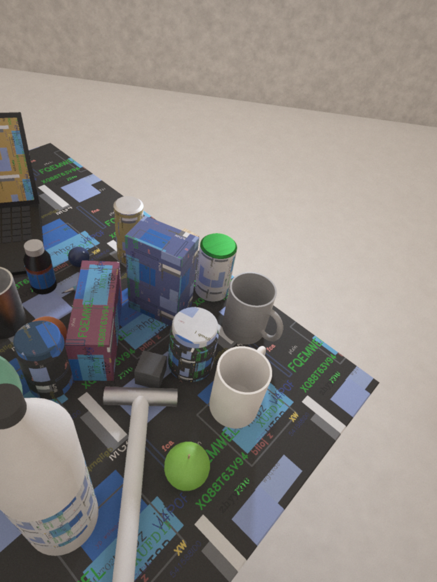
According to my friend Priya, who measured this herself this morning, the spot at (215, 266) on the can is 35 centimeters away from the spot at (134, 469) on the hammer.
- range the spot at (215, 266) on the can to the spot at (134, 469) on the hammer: 35 centimeters
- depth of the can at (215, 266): 75.2 centimeters
